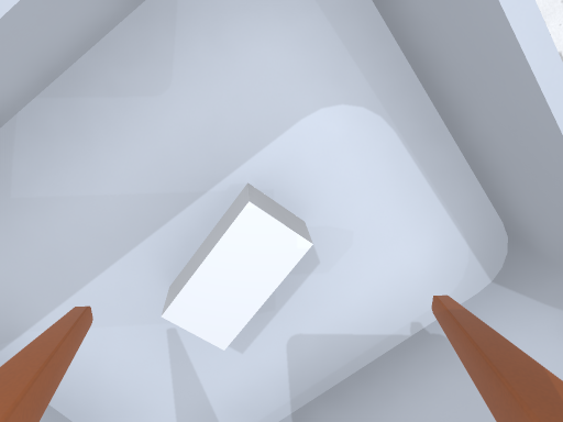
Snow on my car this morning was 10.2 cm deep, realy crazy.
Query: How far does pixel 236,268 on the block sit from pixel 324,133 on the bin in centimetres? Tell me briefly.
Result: Approximately 6.1 cm.
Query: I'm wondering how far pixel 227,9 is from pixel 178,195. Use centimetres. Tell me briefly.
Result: Approximately 7 cm.
